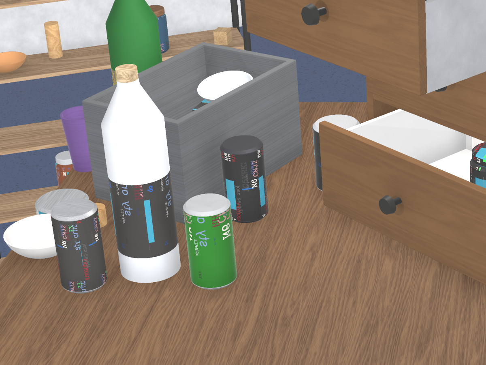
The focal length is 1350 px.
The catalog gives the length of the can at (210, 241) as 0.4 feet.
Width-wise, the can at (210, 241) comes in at 0.2 feet.
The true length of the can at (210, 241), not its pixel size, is 0.4 feet.
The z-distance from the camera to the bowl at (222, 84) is 6.8 feet.
